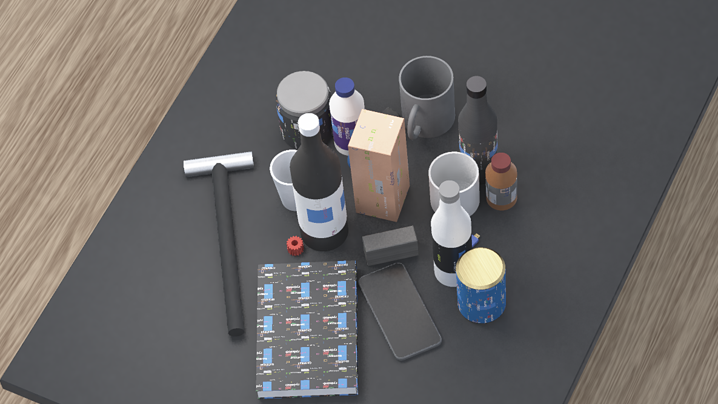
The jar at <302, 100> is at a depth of 3.49 m.
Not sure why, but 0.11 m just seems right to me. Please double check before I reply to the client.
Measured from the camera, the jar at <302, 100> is 3.49 m away.
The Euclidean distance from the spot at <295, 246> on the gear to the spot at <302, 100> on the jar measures 0.23 m.
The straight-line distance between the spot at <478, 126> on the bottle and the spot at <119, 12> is 1.34 m.
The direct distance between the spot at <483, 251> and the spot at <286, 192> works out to 0.34 m.
